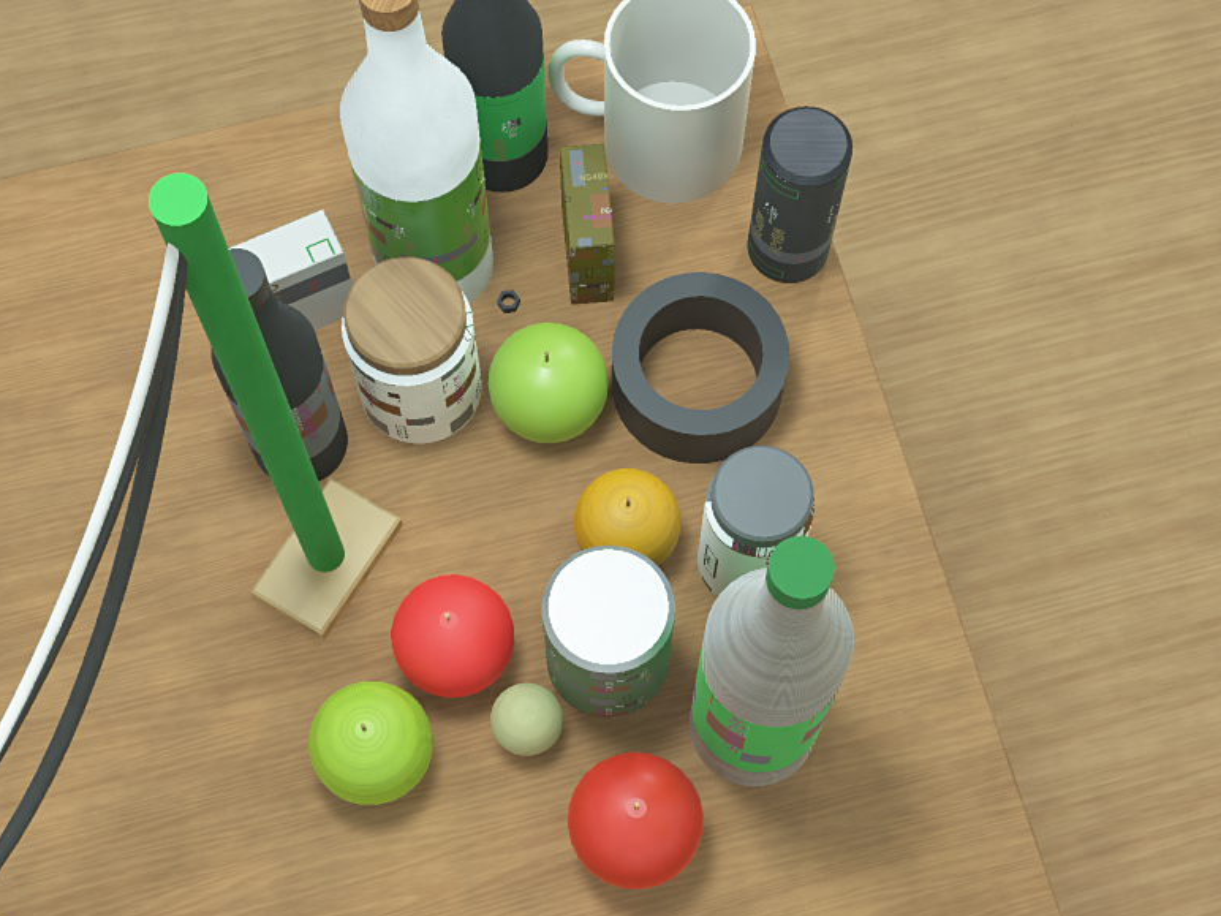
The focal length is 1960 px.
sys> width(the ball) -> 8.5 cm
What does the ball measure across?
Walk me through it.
Physical size = 8.5 cm (your figure)
Answer: 8.5 cm
